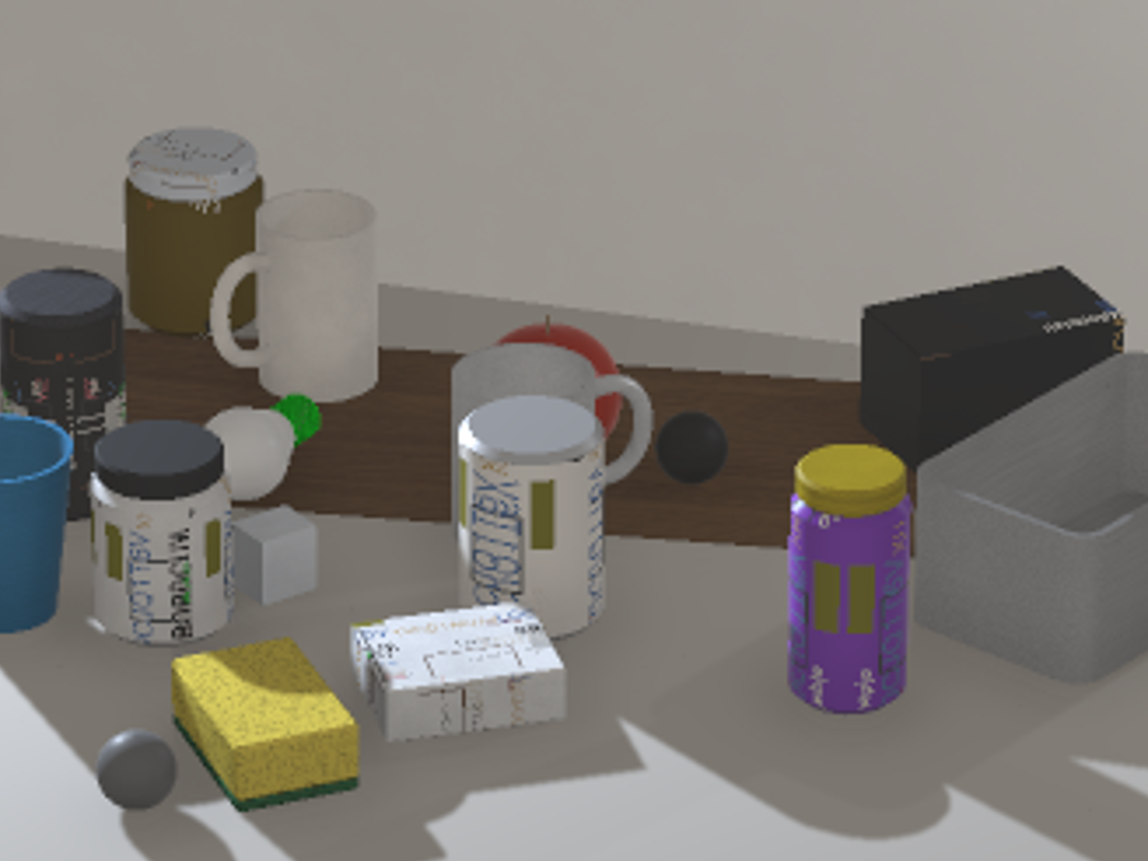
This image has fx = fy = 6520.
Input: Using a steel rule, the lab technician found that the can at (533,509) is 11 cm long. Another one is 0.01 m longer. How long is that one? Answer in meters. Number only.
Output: 0.12
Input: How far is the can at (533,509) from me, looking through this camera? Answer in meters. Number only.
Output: 3.43
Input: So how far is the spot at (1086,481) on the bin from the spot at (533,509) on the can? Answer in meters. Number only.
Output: 0.34
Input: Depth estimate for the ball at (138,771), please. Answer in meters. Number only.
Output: 3.28
